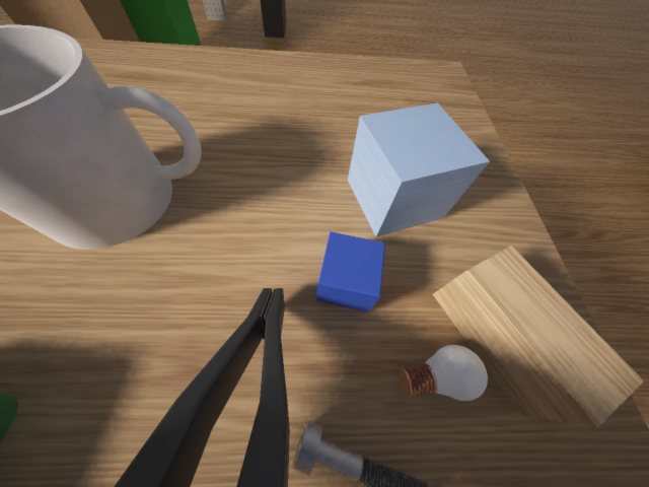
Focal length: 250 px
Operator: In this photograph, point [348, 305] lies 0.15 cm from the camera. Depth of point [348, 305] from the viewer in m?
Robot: About 0.154 m, going by the photo. Is 0.15 cm a typo?
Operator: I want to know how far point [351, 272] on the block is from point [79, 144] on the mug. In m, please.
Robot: approx. 0.149 m
